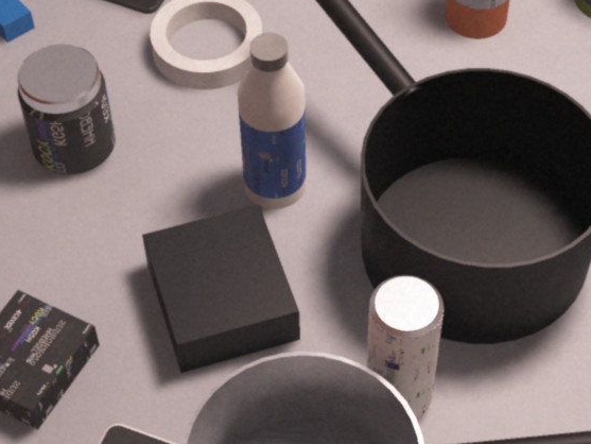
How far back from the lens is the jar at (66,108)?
roughly 1169 millimetres
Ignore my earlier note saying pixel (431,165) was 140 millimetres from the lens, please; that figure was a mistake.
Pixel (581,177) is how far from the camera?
roughly 1167 millimetres
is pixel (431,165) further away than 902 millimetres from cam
yes
